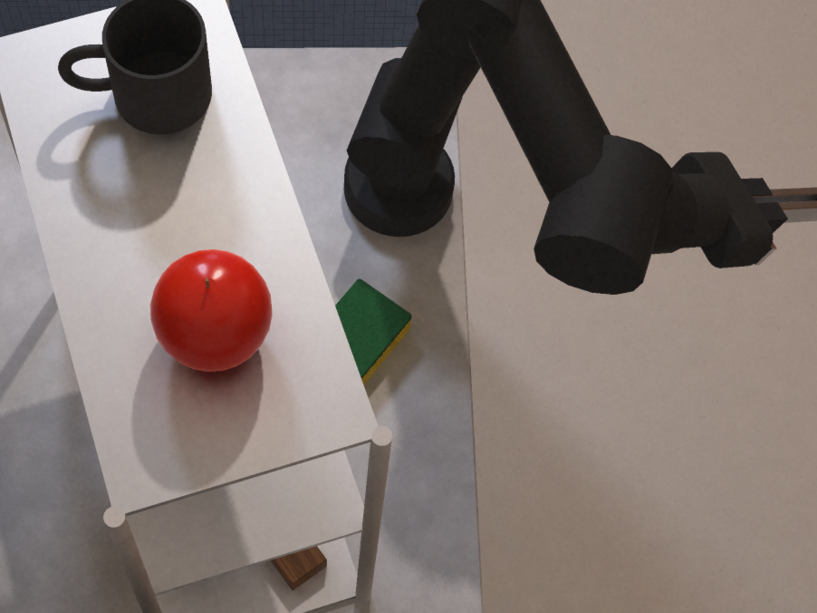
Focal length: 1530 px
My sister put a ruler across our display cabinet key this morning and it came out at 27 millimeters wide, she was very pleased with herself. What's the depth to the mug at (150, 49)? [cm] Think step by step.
True size ≈ 9.6 cm
Opposite edges: (103, 27), (210, 96)
Size in the image = √((210 - 103)² + (96 - 27)²) = 127 px
Depth = focal length × true size / size in the image = 1530 × 9.6 / 127 = 115.7 cm
